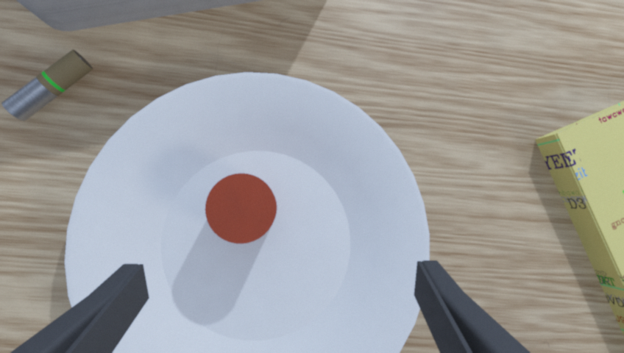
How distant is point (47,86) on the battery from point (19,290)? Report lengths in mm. 120
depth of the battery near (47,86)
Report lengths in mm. 203
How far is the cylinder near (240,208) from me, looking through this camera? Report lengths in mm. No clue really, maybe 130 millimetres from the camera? 183
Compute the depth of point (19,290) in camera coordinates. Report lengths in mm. 204
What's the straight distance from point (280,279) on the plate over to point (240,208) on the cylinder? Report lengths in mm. 59
